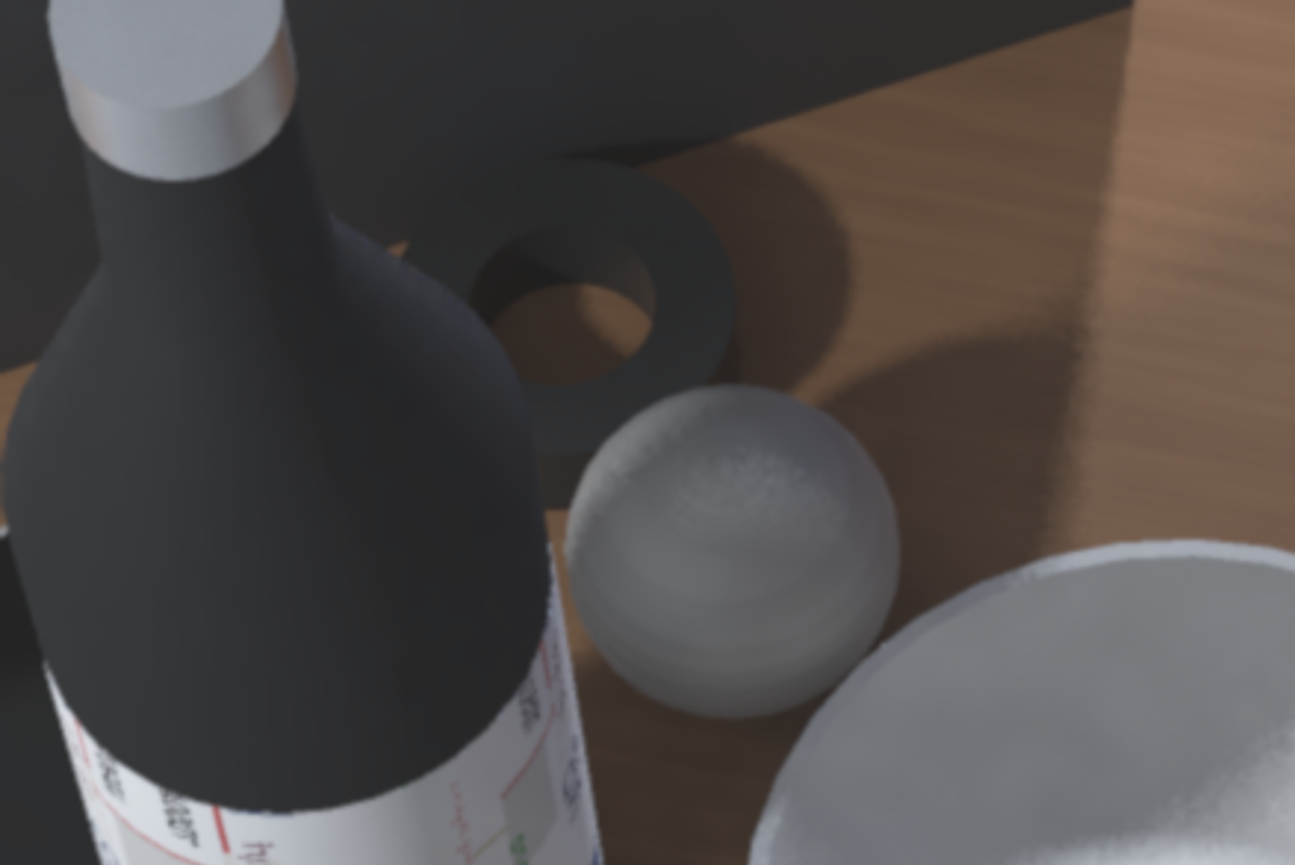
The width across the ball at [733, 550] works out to 0.054 meters.
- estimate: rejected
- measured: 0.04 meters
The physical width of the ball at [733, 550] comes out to 0.04 meters.
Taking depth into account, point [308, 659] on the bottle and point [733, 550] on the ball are 0.129 meters apart.
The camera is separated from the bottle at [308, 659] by 0.75 meters.
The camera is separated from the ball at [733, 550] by 0.874 meters.
